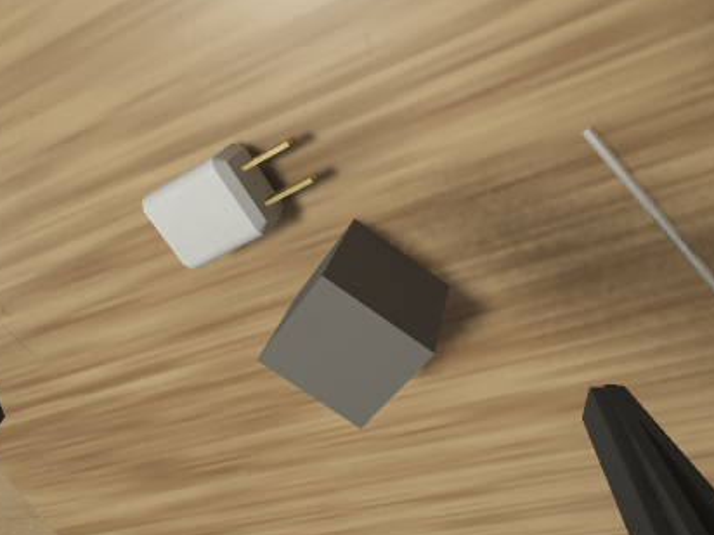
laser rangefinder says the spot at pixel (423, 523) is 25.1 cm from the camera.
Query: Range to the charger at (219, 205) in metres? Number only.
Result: 0.18
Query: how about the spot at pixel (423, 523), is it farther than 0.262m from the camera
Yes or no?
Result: No
